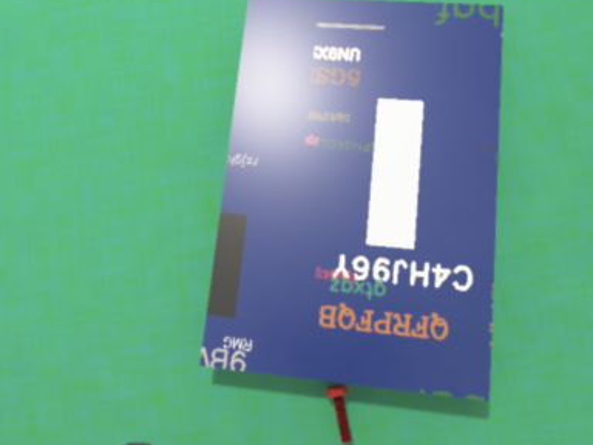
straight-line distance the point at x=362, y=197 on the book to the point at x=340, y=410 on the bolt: 9.5 cm
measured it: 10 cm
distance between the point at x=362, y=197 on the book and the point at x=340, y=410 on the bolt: 10 cm
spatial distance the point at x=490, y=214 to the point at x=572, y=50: 10.6 cm
